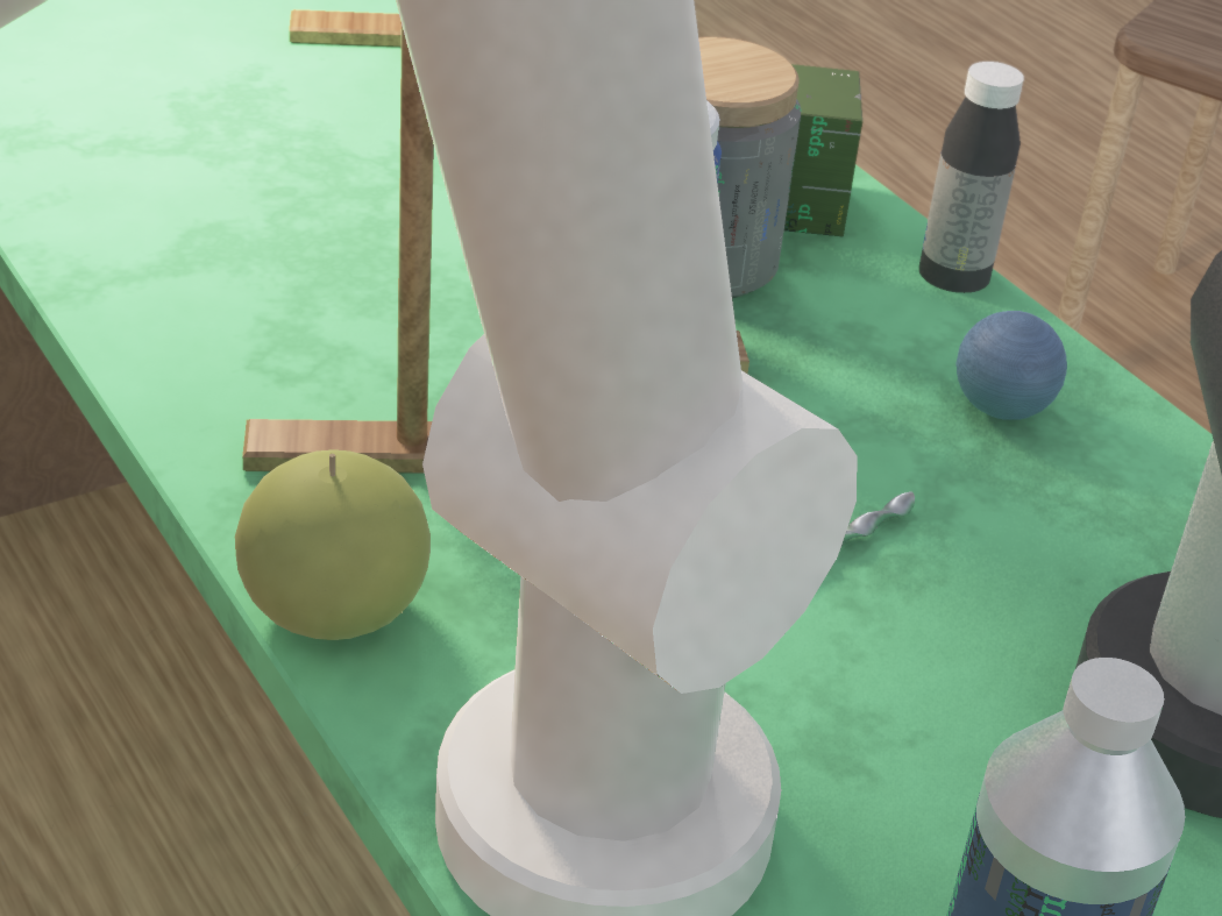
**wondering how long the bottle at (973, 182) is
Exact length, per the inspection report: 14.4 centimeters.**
I'll go with the given 14.4 centimeters.

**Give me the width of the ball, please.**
6 centimeters

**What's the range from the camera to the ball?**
Depth: 109.2 centimeters.

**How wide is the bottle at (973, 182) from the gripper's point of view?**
4.4 centimeters wide.

